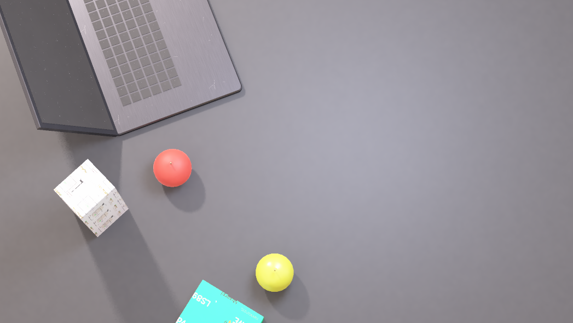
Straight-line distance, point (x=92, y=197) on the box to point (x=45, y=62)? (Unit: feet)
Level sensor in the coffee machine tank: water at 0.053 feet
0.9
